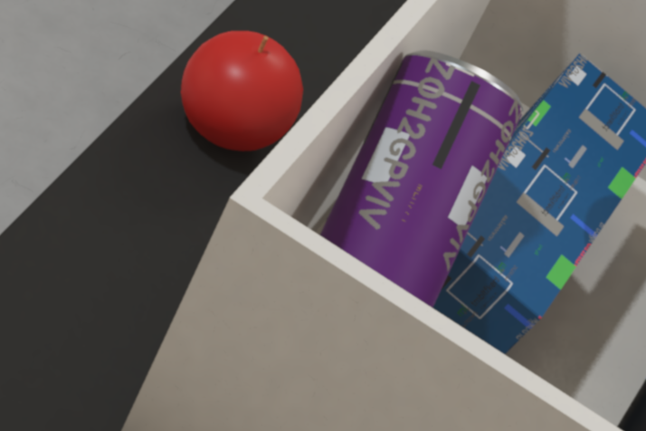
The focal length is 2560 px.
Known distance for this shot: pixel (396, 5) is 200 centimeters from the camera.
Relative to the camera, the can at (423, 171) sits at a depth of 160.1 centimeters.
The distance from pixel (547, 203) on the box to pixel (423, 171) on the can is 16.7 centimeters.
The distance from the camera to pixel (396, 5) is 200 centimeters.
